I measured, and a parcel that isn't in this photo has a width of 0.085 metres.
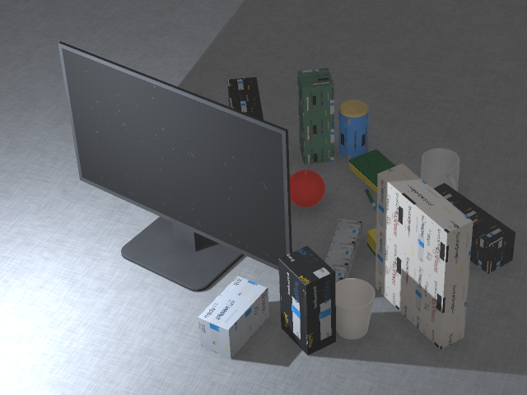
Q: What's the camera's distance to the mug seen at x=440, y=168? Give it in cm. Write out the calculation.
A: Actual span ≈ 7.7 cm
Opposite edges: (422, 167), (459, 170)
Apparent span = √((459 − 422)² + (170 − 167)²) = 37 px
Focal length ≈ 1290 px
Depth = focal length × actual span ÷ apparent span = 1290 × 7.7 ÷ 37 = 268.5 cm
